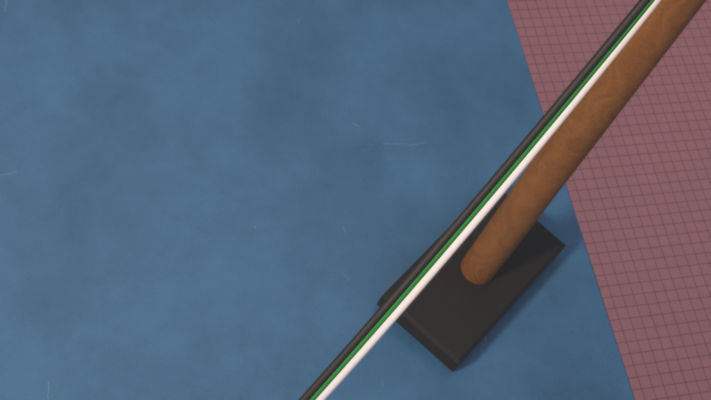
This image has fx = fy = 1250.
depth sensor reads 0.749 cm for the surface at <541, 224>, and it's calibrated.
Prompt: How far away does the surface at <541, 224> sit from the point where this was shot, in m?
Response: That 0.749 cm doesn't fit this picture. I'd estimate 0.749 m.

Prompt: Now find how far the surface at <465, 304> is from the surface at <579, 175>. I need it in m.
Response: 0.89 m.

